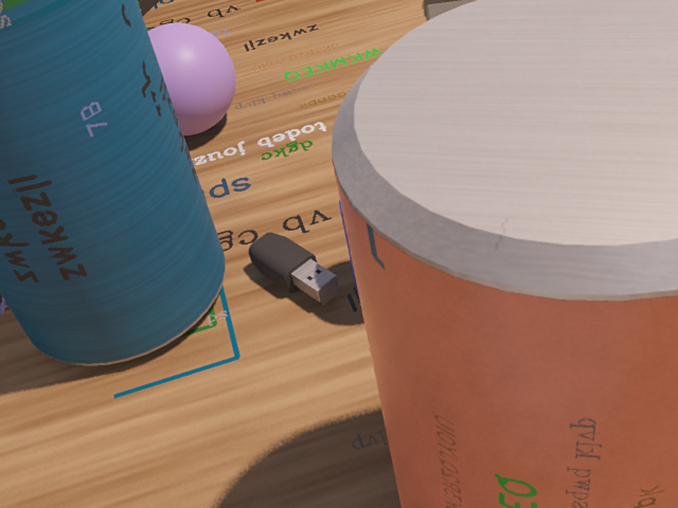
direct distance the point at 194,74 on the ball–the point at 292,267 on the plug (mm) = 95
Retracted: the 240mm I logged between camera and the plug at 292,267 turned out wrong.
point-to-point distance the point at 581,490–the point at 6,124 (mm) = 140
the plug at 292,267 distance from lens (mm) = 245
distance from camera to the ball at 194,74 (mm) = 297
